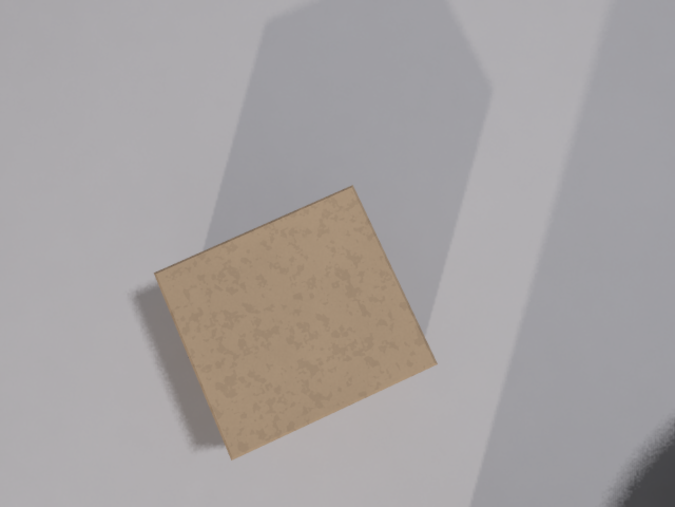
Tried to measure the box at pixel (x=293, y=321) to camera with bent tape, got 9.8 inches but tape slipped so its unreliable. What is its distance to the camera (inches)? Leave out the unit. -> 8.6
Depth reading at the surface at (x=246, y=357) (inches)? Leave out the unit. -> 8.5
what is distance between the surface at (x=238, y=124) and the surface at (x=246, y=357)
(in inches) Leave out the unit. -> 4.4
